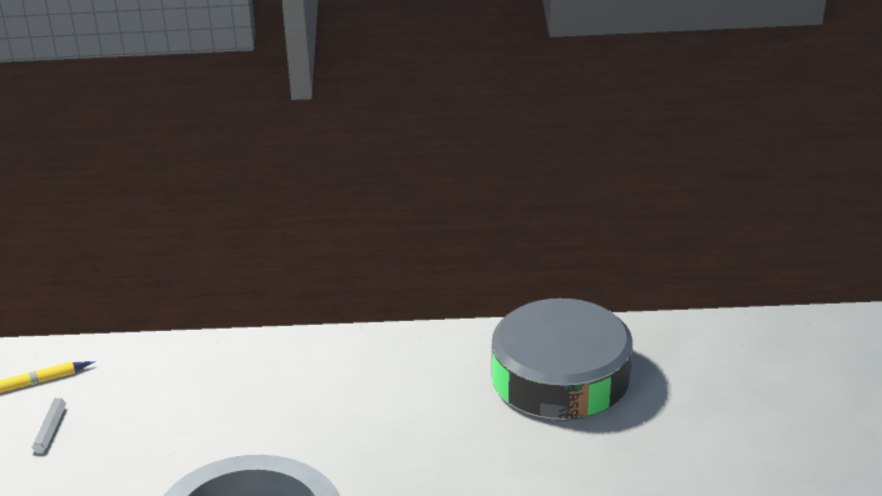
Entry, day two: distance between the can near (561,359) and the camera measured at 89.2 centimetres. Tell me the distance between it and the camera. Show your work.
Depth ≈ 89.2 cm (your figure)
Answer: 89.2 cm
